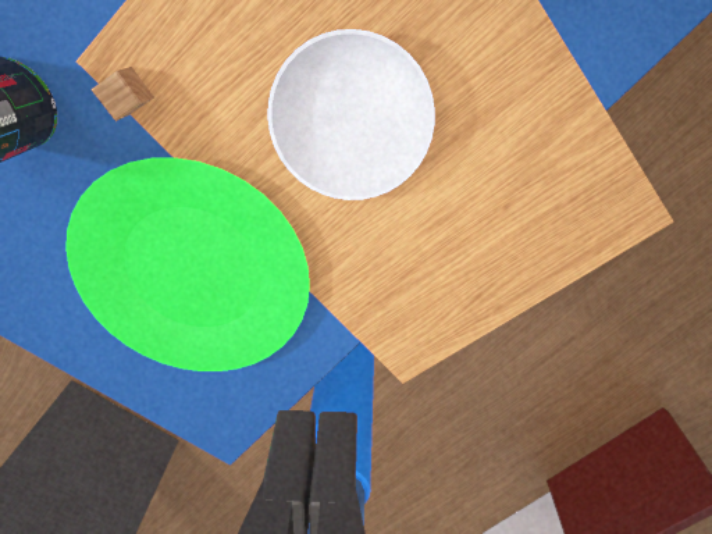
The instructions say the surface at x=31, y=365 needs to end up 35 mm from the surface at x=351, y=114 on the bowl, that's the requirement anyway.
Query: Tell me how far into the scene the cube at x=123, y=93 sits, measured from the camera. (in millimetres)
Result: 389 mm
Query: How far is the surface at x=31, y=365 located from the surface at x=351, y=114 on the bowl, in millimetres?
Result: 1811 mm
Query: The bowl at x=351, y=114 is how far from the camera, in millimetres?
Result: 411 mm
